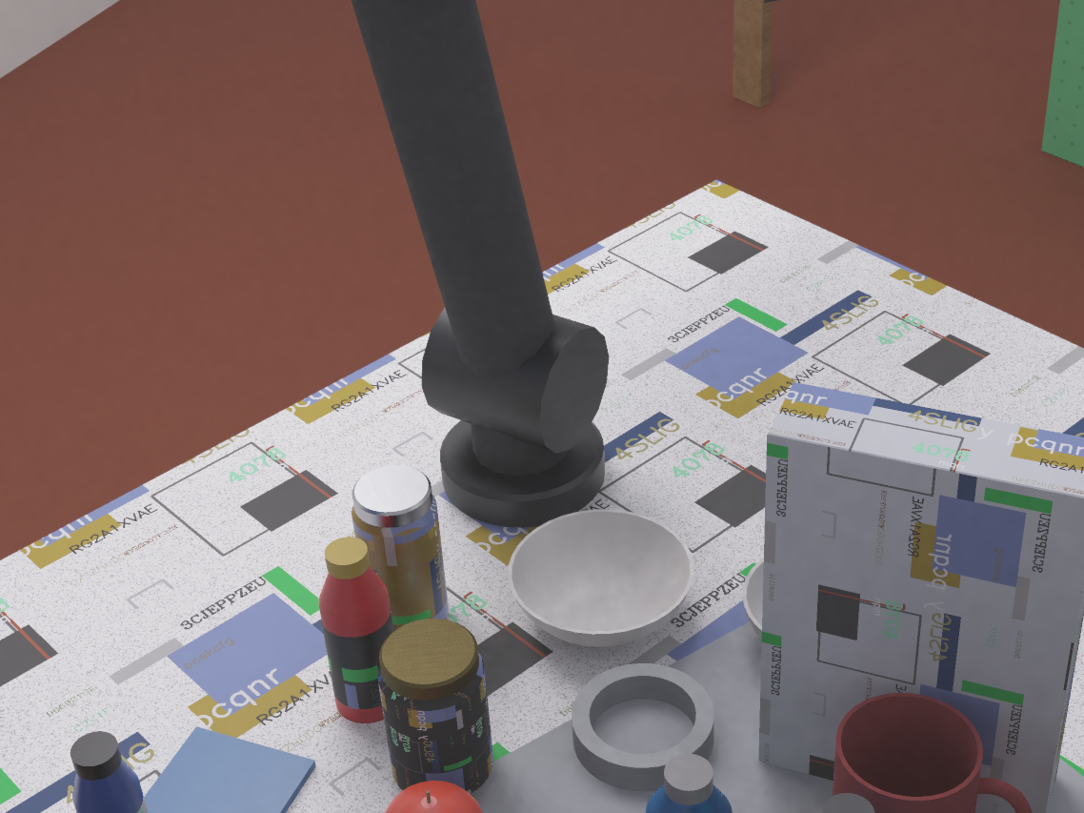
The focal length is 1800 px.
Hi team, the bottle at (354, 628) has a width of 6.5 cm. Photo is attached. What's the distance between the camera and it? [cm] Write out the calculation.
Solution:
Actual size = 6.5 cm (as stated)
Edges: (323, 635), (391, 624)
Size in pixels = sqrt((391 - 323)**2 + (635 - 624)**2) = 69 px
Depth = focal length * actual size / size in pixels = 1800 * 6.5 / 69 = 169.6 cm
